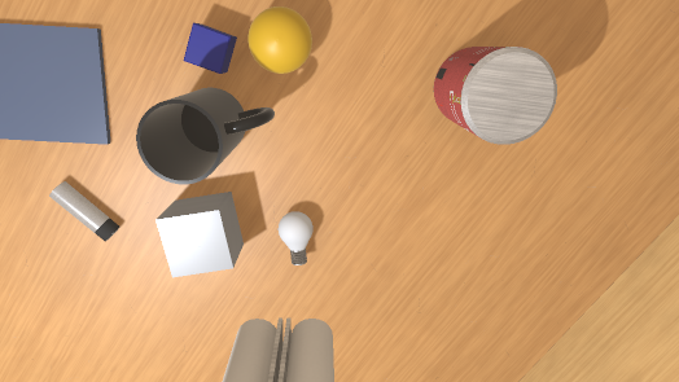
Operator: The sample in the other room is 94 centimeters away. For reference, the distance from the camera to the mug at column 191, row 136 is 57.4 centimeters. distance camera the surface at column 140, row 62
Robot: 55.4 centimeters
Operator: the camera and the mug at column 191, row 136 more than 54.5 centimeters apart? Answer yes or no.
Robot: yes
